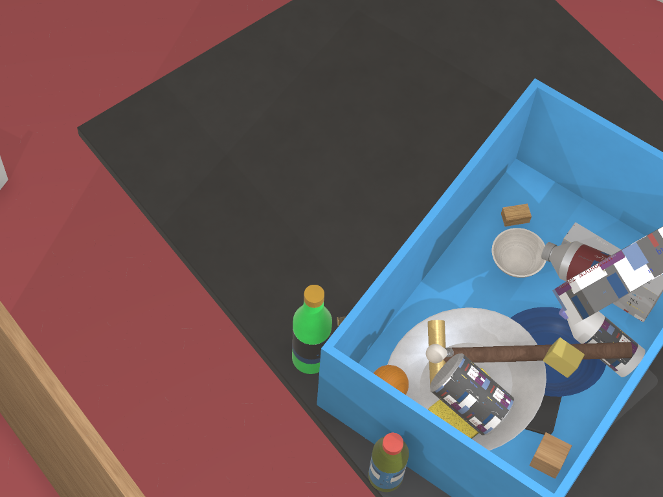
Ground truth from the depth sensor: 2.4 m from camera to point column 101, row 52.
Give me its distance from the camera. 2.4 m.
